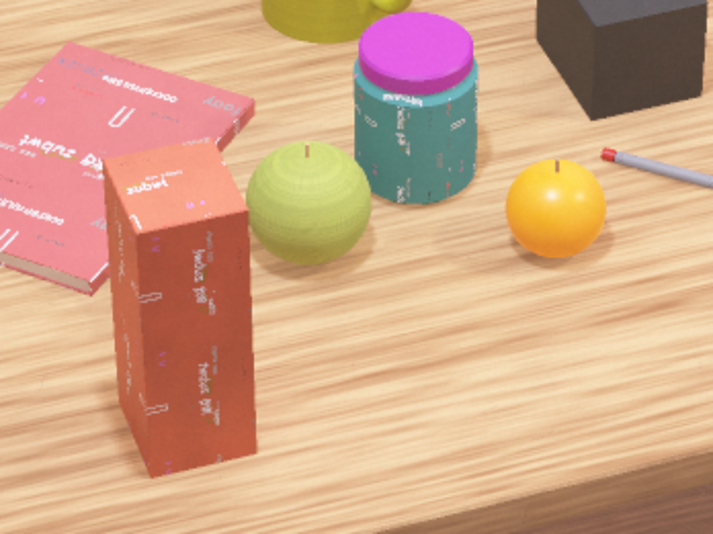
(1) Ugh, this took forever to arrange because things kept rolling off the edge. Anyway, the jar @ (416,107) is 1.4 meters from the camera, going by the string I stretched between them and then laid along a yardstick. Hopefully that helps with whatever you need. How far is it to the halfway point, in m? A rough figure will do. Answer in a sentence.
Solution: It works out to 0.7 meters.
